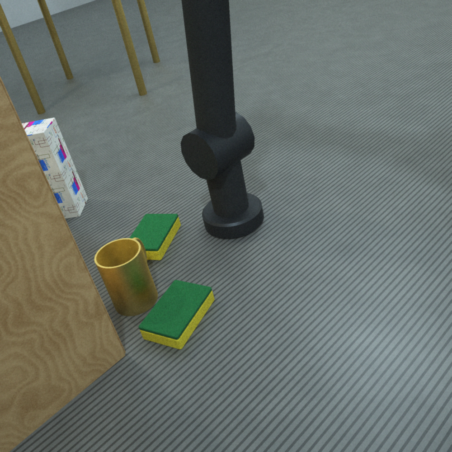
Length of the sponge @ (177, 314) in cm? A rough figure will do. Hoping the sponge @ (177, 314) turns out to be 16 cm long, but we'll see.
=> 11
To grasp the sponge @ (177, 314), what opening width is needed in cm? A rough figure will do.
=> 8
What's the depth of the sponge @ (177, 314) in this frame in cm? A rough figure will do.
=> 74
